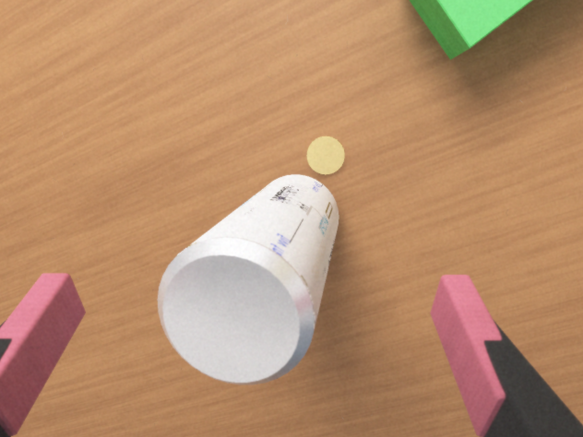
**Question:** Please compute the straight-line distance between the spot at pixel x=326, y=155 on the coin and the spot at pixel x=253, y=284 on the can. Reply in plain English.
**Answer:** It's about 0.135 metres.

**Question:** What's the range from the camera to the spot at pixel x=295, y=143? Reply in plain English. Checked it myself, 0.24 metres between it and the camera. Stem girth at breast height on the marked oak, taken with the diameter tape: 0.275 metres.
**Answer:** 0.24 metres, as you mentioned.

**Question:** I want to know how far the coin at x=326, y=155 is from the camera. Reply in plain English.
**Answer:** That's 0.237 metres.

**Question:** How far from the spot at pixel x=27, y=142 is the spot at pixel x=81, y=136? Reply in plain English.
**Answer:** It comes to 0.043 metres.

